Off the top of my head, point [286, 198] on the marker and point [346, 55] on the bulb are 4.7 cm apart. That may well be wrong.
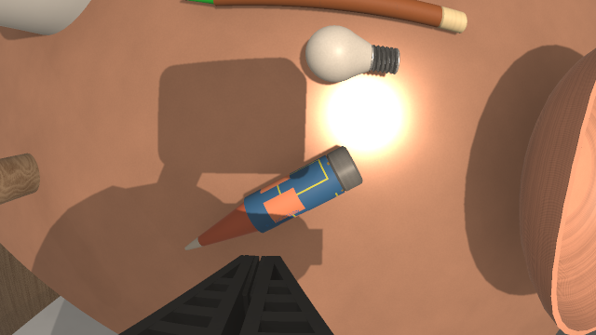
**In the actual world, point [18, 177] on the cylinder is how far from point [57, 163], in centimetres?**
3.3 cm

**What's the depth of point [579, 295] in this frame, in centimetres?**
9.7 cm

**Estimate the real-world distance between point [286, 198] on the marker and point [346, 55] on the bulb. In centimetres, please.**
6.2 cm

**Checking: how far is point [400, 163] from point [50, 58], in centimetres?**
22.4 cm

